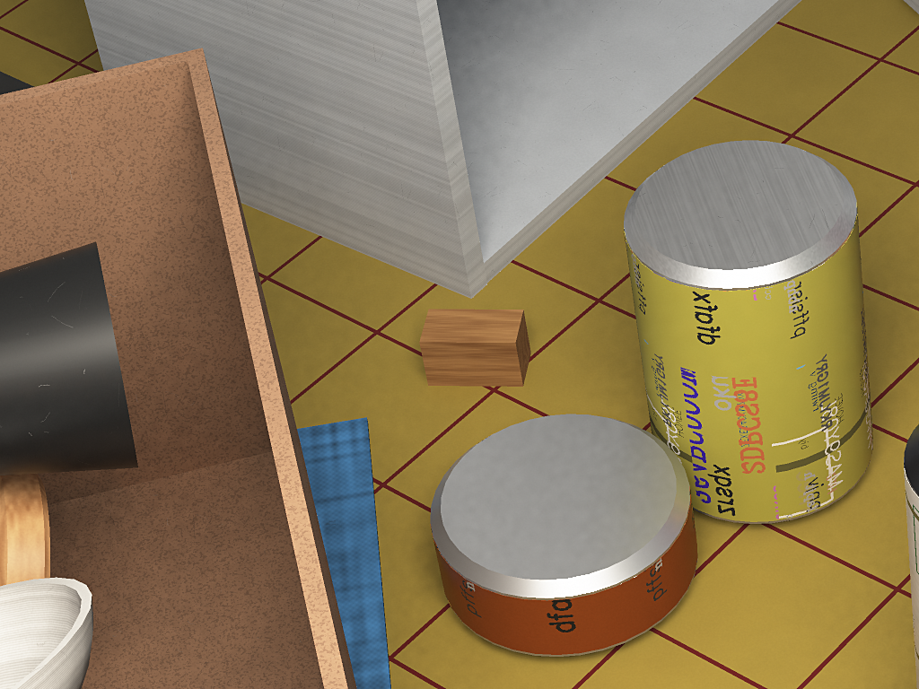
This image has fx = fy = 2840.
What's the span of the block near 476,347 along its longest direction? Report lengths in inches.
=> 1.5 in
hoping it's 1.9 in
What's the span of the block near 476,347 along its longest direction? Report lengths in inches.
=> 1.5 in
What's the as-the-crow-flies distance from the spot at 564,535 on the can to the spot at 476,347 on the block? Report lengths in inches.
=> 4.8 in
